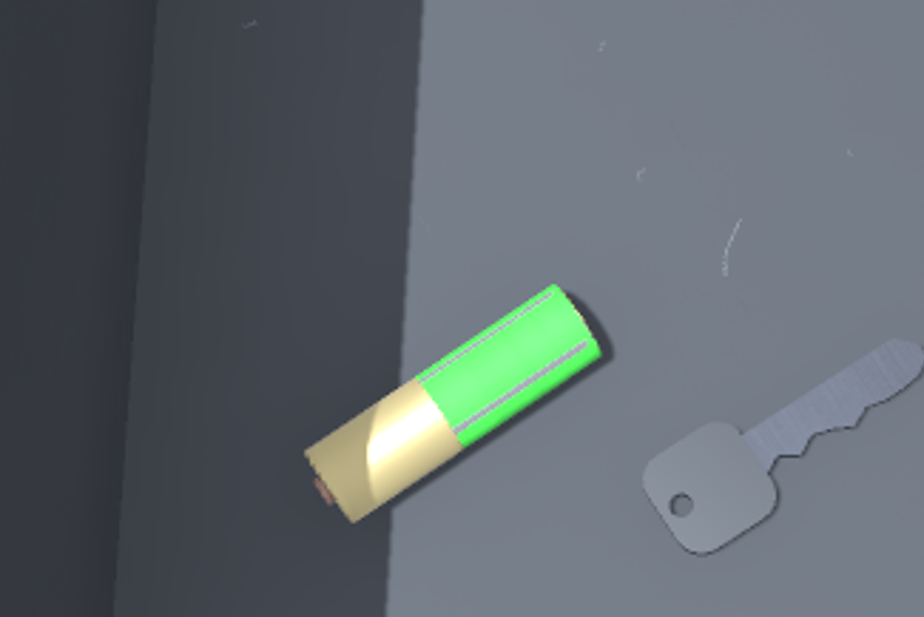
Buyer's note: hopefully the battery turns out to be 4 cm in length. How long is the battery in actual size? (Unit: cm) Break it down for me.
Depth ≈ 66.2 cm
Edges: (322, 491), (580, 318)
Size in the image = √((580 − 322)² + (491 − 318)²) = 311 px
Focal length ≈ 4060 px
True size = depth × size in the image / focal length = 66.2 × 311 / 4060 = 5.1 cm
